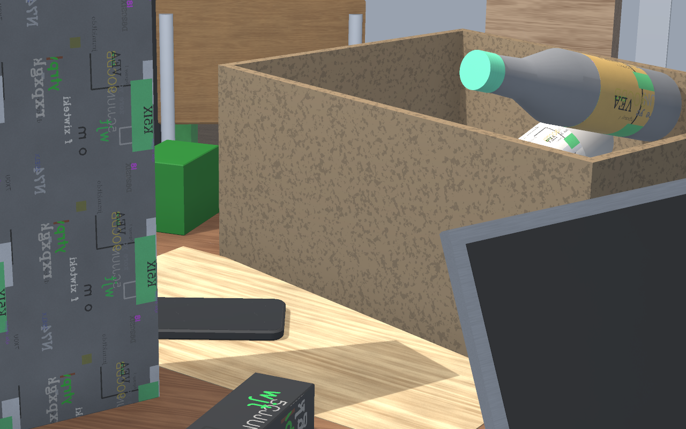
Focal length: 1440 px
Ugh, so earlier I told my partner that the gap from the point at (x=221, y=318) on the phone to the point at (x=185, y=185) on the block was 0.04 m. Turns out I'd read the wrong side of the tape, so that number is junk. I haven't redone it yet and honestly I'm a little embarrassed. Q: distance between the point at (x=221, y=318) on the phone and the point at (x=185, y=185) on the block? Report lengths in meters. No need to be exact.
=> 0.24
